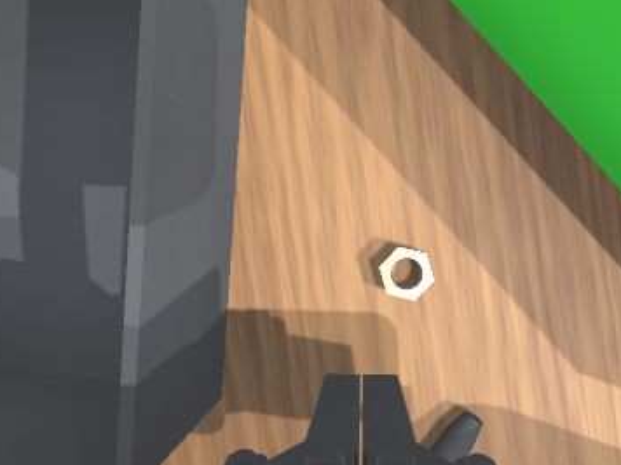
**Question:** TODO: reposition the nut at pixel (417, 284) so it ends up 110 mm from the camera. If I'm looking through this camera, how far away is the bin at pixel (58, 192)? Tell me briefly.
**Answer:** Seen from the camera, the bin at pixel (58, 192) lies at a depth of 154 mm.

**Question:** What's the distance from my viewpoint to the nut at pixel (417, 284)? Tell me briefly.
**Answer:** Measured from the camera, the nut at pixel (417, 284) is 139 mm away.

